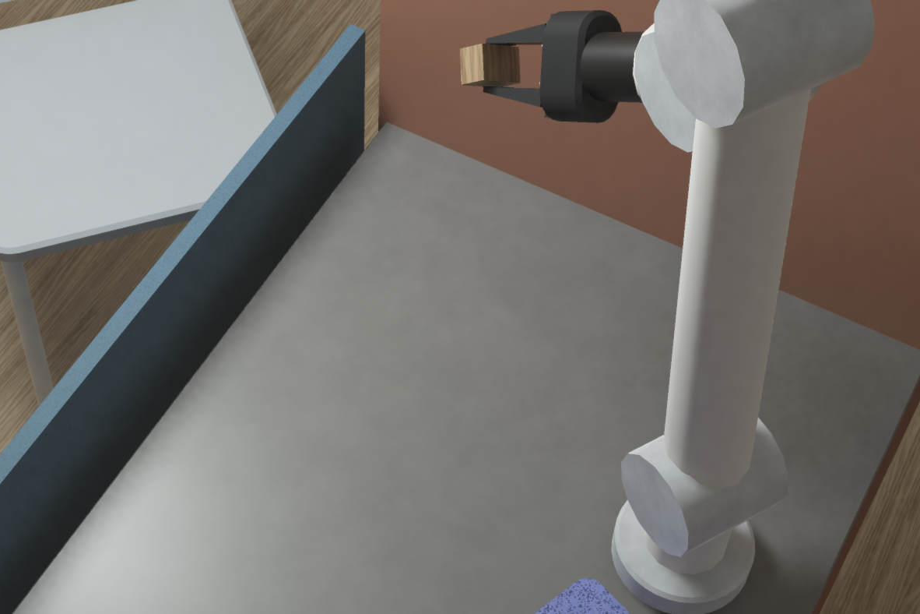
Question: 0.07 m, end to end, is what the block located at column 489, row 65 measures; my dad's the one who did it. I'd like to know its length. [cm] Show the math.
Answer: True size ≈ 7.0 cm (from the question)
Answer: 7.0 cm
